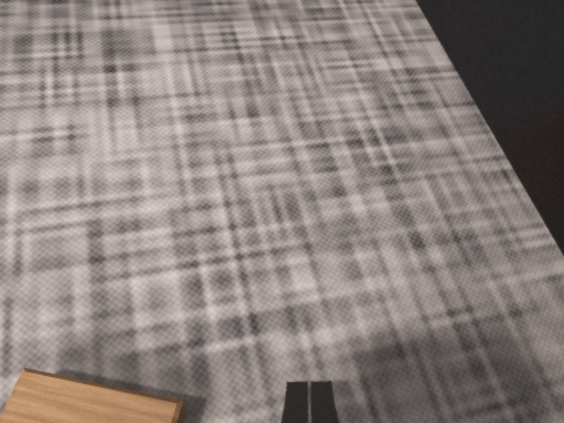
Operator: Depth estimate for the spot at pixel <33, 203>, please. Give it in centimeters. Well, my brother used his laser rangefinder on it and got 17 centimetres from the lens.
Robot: 17
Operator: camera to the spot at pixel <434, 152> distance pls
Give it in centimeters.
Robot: 20.1
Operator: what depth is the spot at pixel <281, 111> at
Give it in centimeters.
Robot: 20.4
